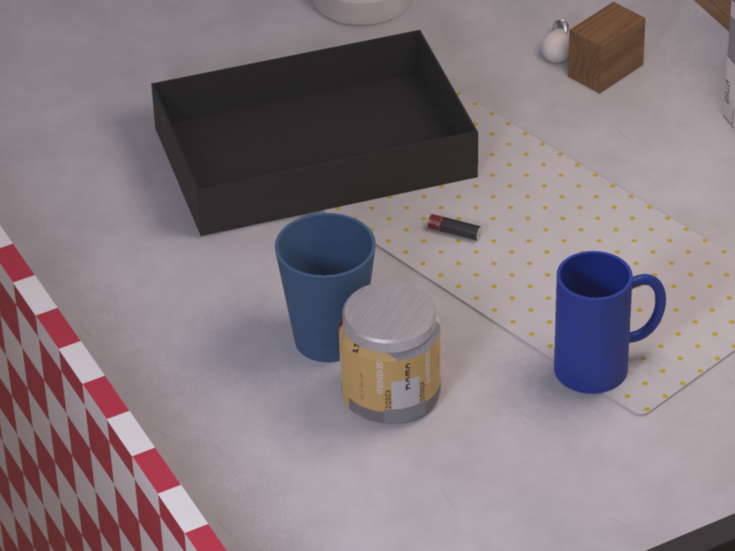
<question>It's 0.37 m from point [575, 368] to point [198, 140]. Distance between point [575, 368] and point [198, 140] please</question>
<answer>0.37 m.</answer>
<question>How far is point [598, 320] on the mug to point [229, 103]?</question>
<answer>0.4 m.</answer>
